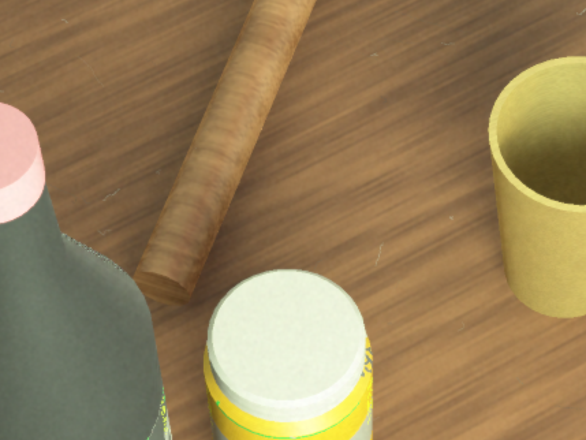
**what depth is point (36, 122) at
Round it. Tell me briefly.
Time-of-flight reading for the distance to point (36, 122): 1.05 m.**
The distance between the lens and point (36, 122) is 1.05 m.

